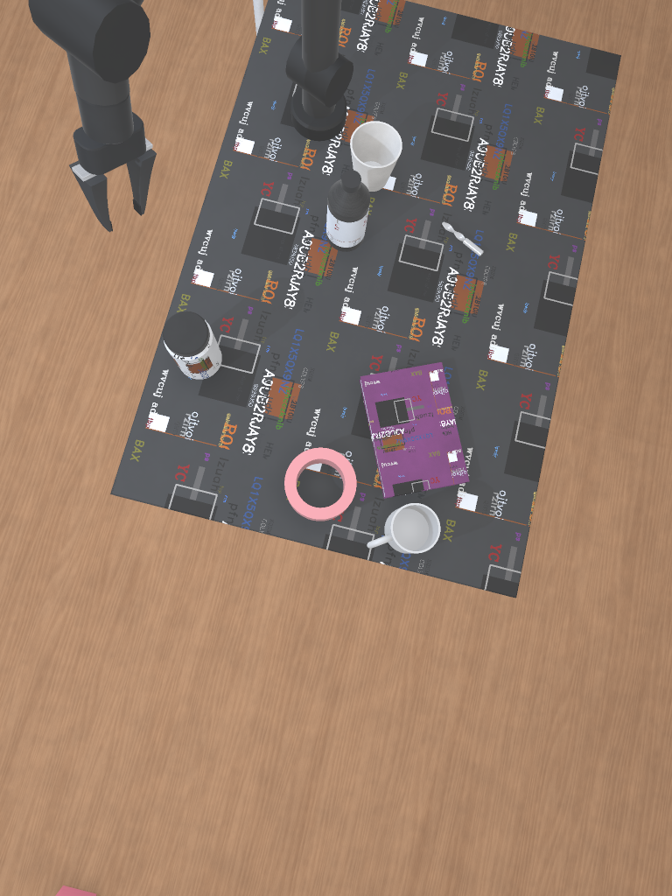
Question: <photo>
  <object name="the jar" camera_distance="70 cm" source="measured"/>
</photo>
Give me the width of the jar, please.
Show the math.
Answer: Depth = 70.0 cm (given)
Opposite edges: (172, 355), (212, 335)
Apparent size = √((212 − 172)² + (355 − 335)²) = 45 px
Focal length ≈ 620 px
Real size = depth × apparent size / focal length = 70.0 × 45 / 620 = 5.1 cm
